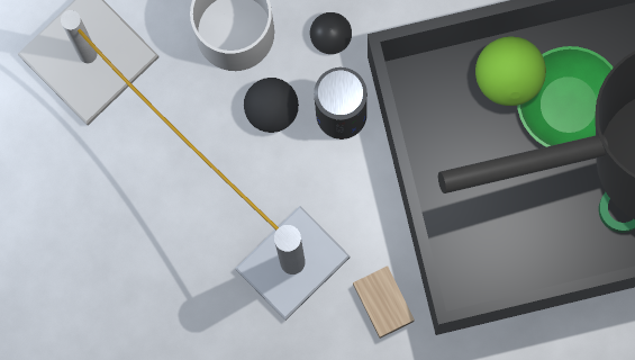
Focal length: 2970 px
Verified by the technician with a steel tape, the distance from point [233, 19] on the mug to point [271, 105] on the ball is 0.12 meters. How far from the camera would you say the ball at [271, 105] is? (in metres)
3.04 meters.

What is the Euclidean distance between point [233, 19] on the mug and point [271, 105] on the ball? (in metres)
0.12 meters.

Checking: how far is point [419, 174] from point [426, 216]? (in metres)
0.04 meters.

